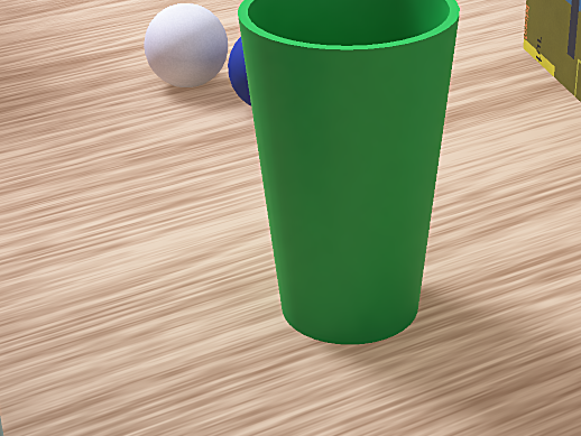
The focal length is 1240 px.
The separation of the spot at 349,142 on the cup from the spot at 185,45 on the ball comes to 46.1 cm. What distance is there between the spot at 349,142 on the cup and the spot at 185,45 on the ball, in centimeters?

46.1 cm

